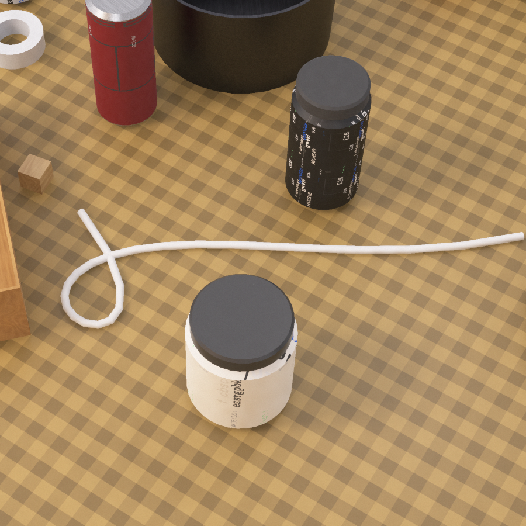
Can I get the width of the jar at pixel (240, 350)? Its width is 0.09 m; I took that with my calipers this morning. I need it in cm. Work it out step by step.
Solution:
True size ≈ 9.0 cm (as stated)
So the width is 9.0 cm.
